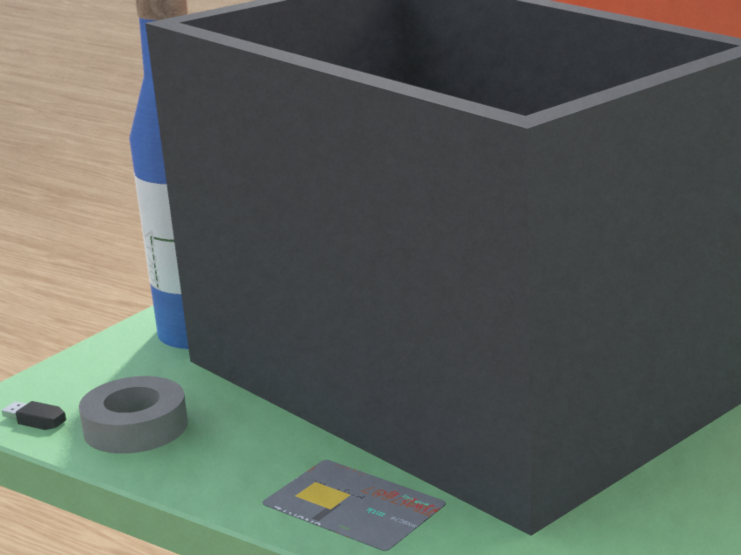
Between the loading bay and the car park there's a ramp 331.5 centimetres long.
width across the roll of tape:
5.8 centimetres
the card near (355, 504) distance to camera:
74.6 centimetres
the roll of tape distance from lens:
79.7 centimetres
